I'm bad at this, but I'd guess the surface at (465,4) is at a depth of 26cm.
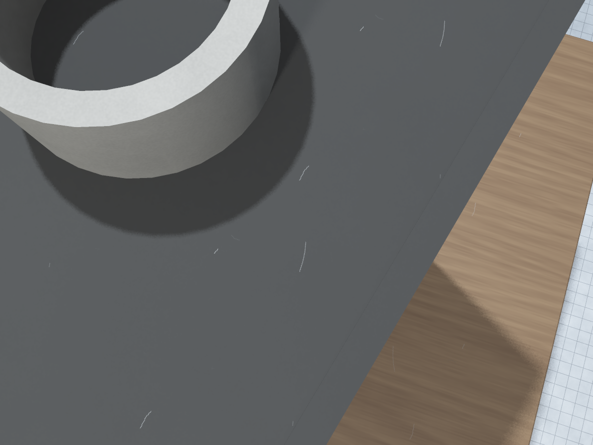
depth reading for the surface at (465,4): 21.5cm
